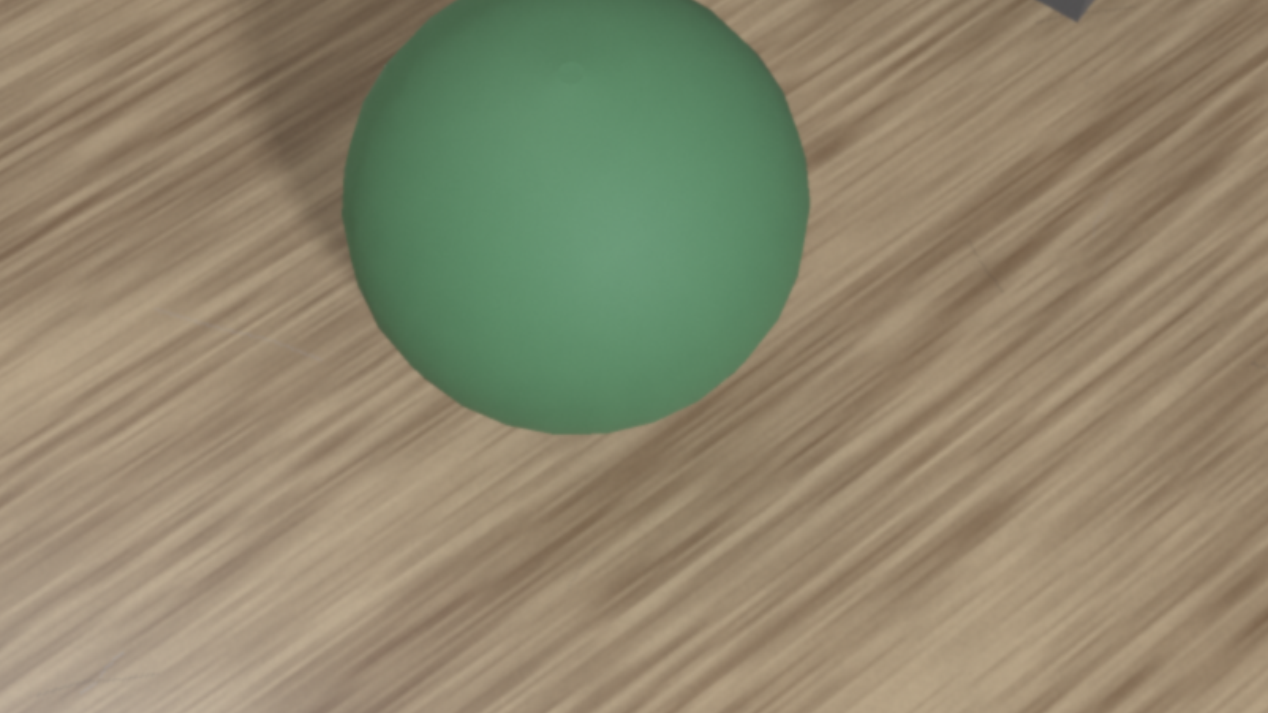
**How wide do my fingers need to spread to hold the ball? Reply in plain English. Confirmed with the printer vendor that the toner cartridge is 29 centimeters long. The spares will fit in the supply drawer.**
Probably around 5.4 centimeters.

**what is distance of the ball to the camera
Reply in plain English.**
It's 20 centimeters away.

